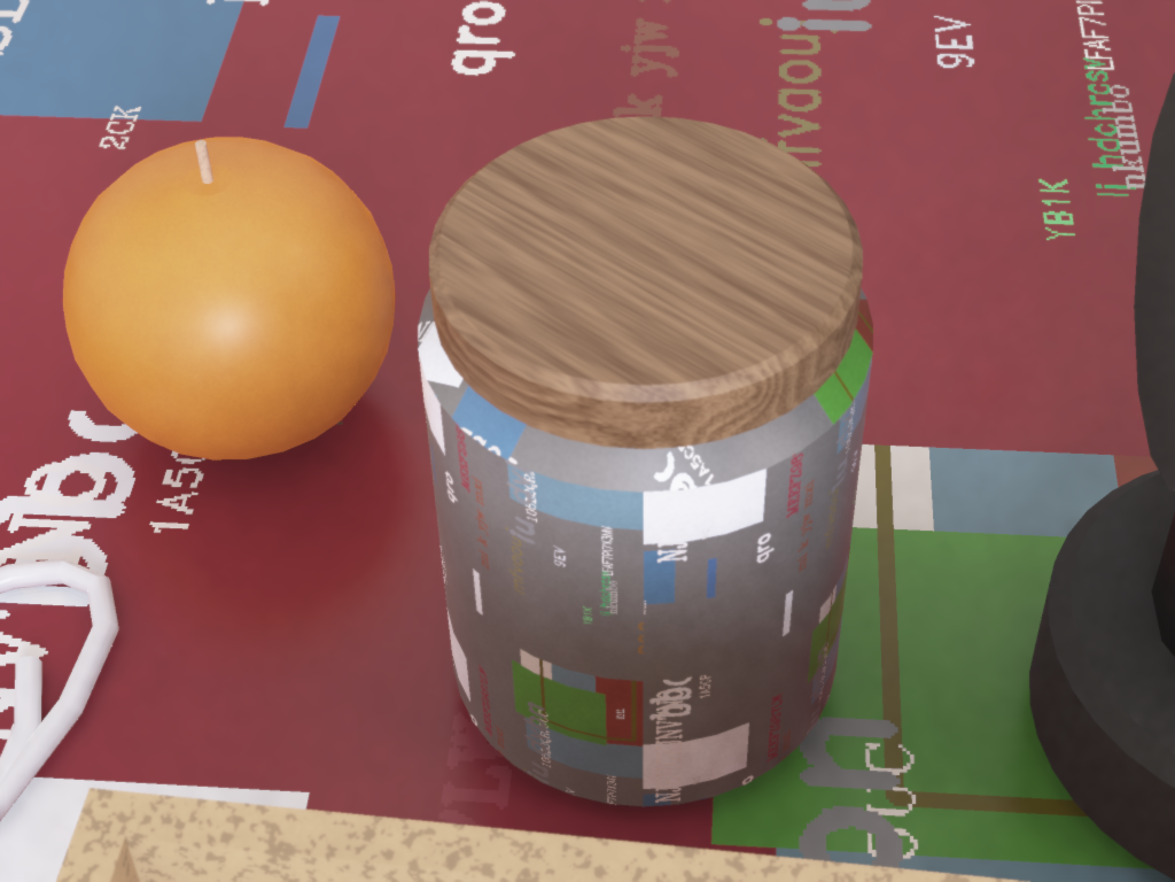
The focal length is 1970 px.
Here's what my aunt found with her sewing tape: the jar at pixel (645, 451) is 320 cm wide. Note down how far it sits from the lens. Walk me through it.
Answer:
320 cm can't be right, so I'll go by the picture.
Physical span ≈ 7.9 cm
Edges: (430, 461), (860, 461)
Span in pixels = 860 - 430 = 430 px
Distance = focal length * physical span / span in pixels = 1970 * 7.9 / 430 = 36.2 cm
